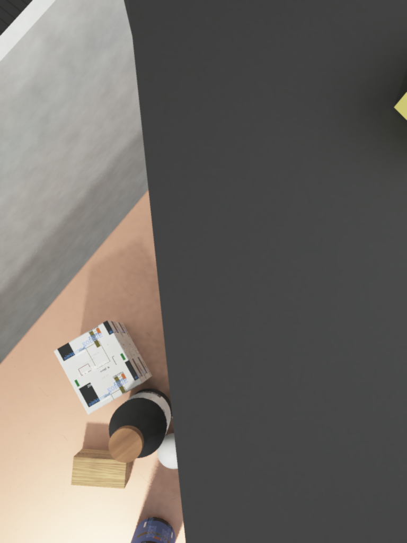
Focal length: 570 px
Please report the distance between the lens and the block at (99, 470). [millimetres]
Approx. 682mm.
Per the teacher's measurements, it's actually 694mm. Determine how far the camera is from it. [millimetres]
694mm.
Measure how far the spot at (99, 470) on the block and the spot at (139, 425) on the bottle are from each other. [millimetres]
Approx. 179mm.
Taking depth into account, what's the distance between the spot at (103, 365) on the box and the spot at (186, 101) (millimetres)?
Approx. 471mm.
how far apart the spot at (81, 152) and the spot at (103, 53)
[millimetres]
Approx. 225mm.
